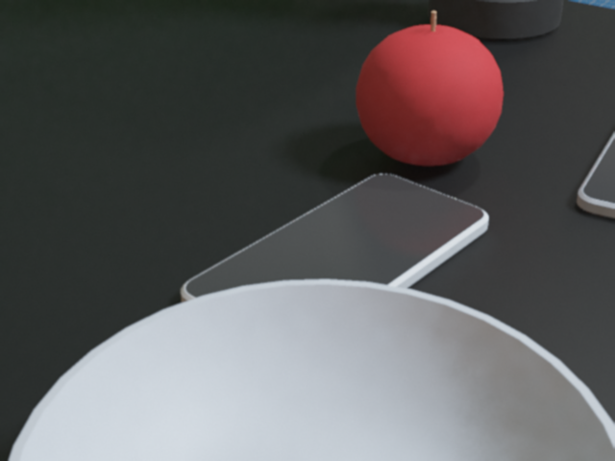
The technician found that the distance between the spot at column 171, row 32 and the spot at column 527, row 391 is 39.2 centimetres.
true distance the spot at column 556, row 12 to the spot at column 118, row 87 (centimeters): 26.4
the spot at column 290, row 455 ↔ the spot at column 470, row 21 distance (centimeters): 35.8
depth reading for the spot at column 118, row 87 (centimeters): 48.8
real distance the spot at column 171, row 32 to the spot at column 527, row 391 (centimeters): 39.2
